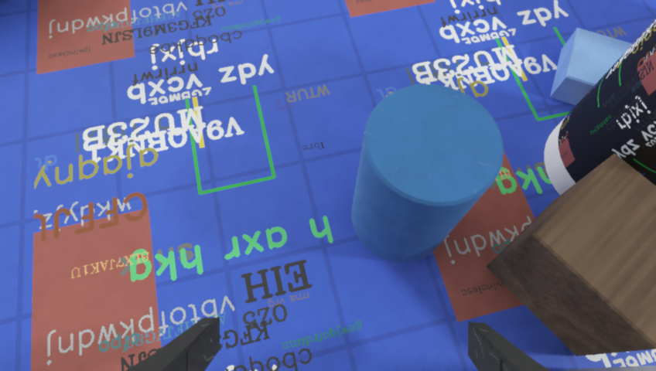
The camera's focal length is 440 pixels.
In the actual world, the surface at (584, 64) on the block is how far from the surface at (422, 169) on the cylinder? ~146 mm
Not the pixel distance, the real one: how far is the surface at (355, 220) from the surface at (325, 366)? I get 64 mm.
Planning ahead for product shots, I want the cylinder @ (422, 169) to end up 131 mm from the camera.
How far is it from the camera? Close to 141 mm.
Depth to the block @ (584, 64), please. Looks like 228 mm.
